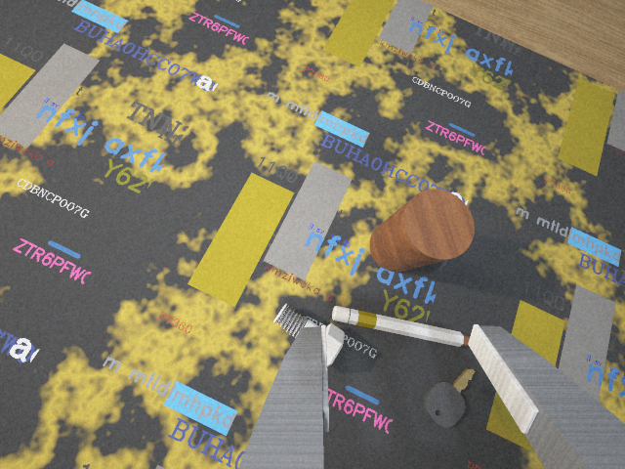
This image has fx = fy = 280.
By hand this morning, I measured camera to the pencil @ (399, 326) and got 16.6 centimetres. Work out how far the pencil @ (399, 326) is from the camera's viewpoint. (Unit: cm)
16.6

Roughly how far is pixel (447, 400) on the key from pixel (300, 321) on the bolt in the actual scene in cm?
9.7

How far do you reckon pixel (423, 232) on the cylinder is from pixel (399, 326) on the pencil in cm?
6.6

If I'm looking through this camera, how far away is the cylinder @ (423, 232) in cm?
12.9

